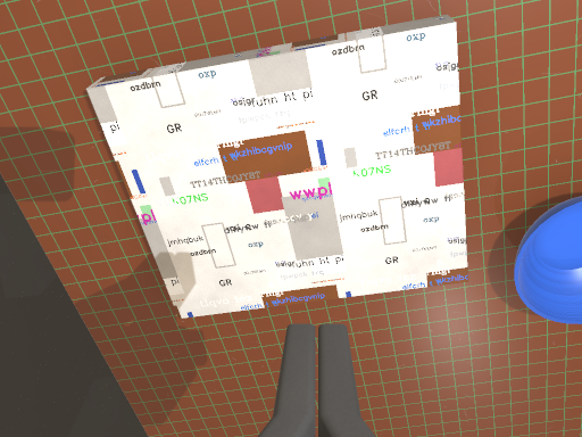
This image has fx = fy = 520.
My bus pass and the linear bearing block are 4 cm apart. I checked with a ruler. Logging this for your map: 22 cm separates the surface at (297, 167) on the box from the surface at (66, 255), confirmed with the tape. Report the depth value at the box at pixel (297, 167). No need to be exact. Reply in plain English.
The camera is separated from the box at pixel (297, 167) by 36 cm.

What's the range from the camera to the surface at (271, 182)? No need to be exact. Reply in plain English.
The distance between the lens and the surface at (271, 182) is 36 cm.

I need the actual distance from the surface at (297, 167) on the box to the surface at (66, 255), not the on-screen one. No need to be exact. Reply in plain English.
As the crow flies, the surface at (297, 167) on the box to the surface at (66, 255) is 22 cm.

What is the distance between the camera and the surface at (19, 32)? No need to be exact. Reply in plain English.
The camera depth at the surface at (19, 32) is 35 cm.

